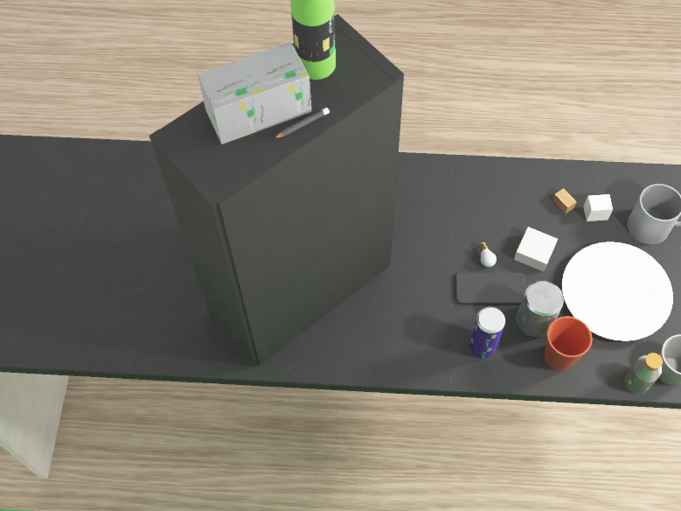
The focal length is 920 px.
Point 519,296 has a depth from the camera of 186 cm.
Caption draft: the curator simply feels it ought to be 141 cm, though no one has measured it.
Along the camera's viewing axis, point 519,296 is 186 cm out.
